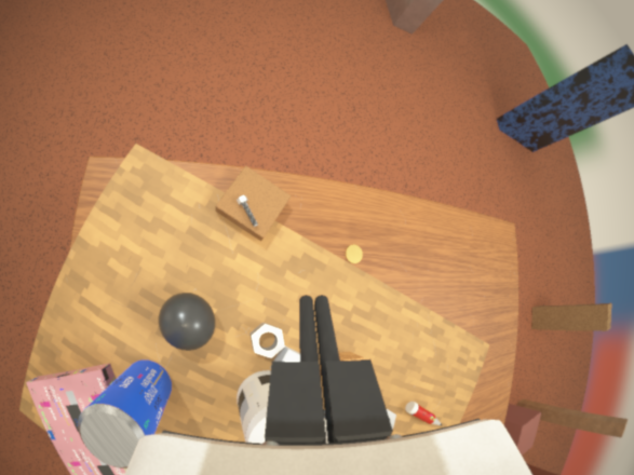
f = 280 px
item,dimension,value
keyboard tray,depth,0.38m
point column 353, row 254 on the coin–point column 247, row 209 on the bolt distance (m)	0.14
